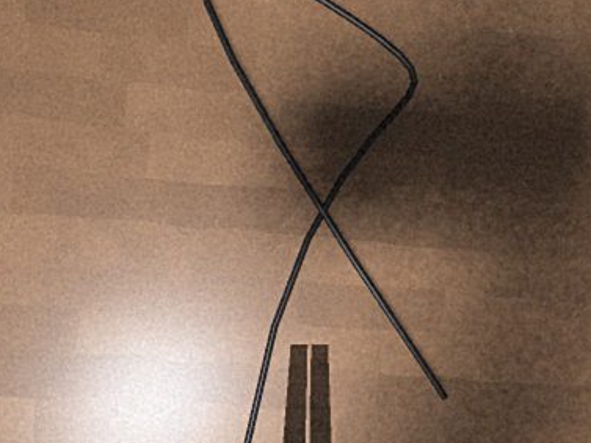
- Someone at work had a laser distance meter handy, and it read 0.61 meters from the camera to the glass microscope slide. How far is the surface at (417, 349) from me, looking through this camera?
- ~0.23 meters
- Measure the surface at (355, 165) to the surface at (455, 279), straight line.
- ~0.066 meters
